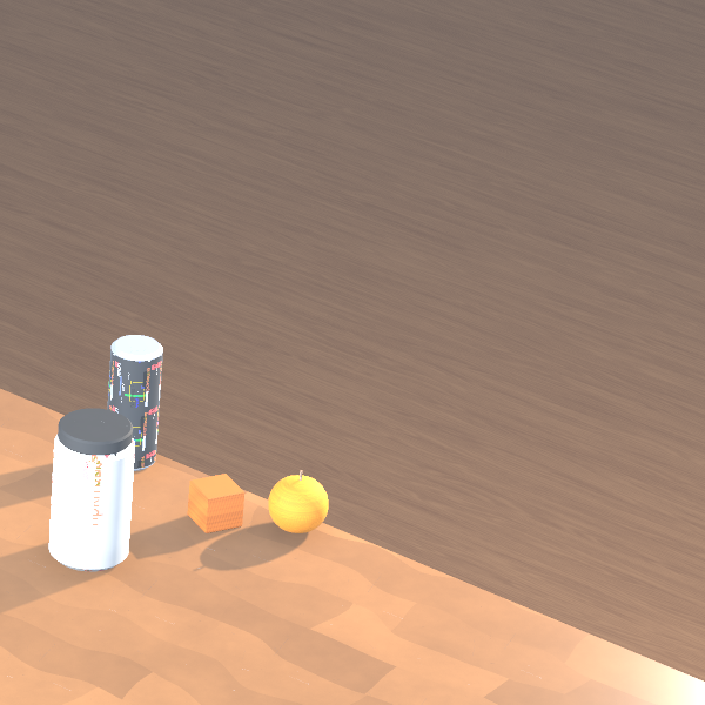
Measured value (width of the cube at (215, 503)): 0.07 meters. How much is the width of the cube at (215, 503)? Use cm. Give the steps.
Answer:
True span = 7.0 cm (given)
No estimate is needed, so the answer is 7.0 cm.
